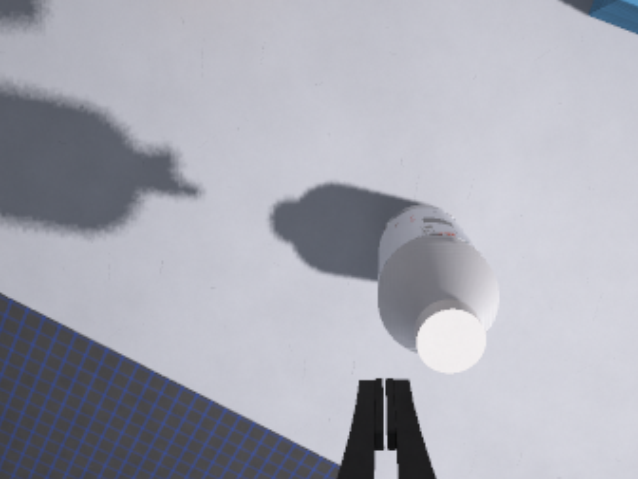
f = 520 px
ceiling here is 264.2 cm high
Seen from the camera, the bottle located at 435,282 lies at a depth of 24 cm.
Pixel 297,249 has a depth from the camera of 40 cm.
